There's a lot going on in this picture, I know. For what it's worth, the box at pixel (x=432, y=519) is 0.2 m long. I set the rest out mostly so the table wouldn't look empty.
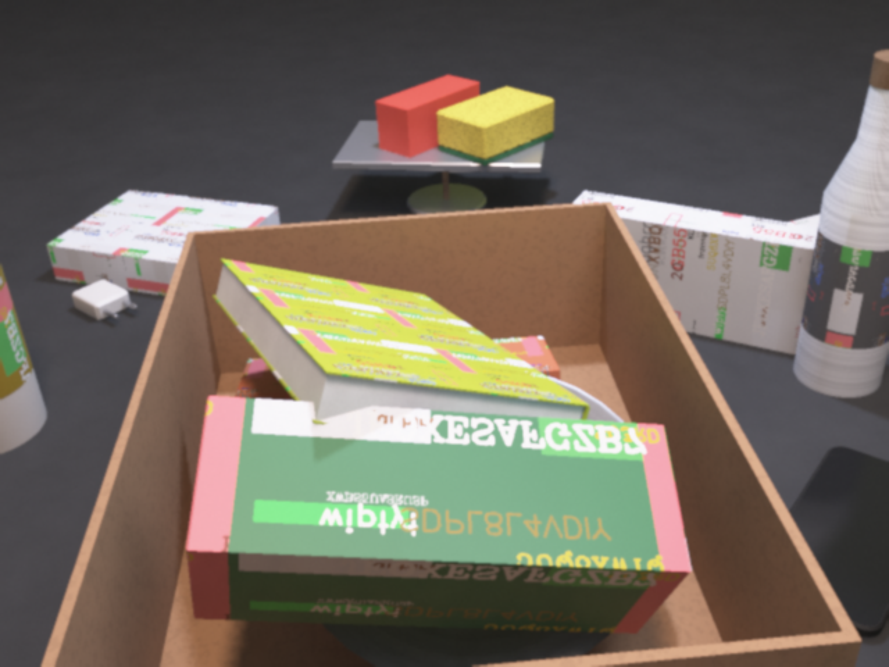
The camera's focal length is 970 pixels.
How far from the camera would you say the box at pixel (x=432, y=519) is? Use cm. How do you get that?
True size = 20.0 cm (given)
Edges: (192, 507), (682, 524)
Size in pixels = √((682 - 192)² + (524 - 507)²) = 490 px
Distance from the camera = focal length × true size / size in pixels = 970 × 20.0 / 490 = 39.6 cm
